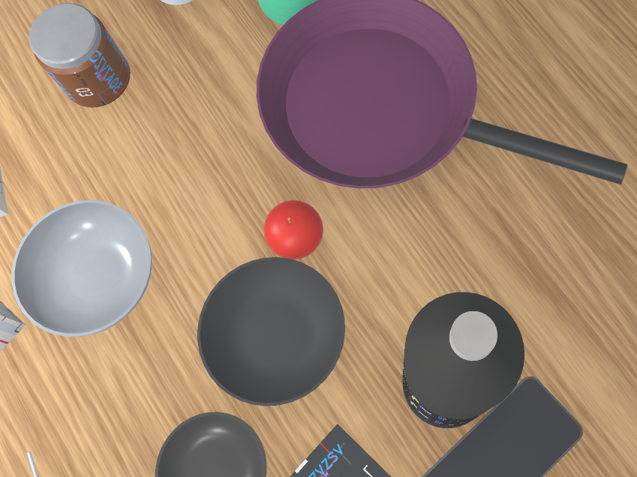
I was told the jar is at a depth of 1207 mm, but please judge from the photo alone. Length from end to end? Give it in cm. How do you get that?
Distance: about 88.1 cm
Edge pixels: (43, 12), (118, 97)
Span in pixels = sqrt((118 - 43)^2 + (97 - 12)^2) = 113 px
Focal length: about 810 px
Physical span = distance * span in pixels / focal length = 88.1 * 113 / 810 = 12.3 cm
